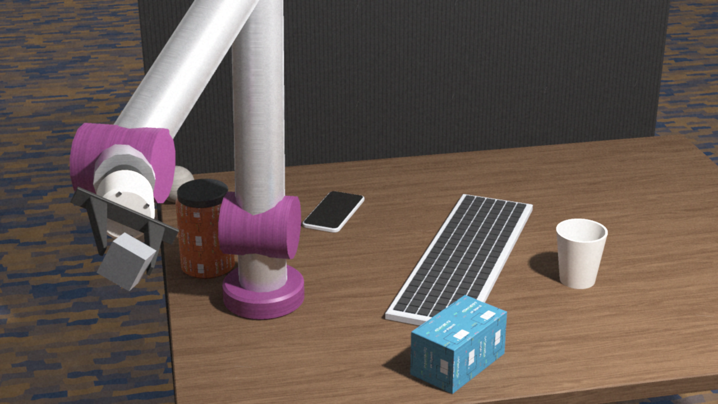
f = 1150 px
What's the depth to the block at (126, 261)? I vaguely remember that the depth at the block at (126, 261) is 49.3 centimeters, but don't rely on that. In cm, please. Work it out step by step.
Real span: about 4.3 cm
Opposite edges: (108, 251), (144, 271)
Span in pixels = sqrt((144 - 108)^2 + (271 - 251)^2) = 41 px
Distance = focal length * real span / span in pixels = 1150 * 4.3 / 41 = 120.6 cm
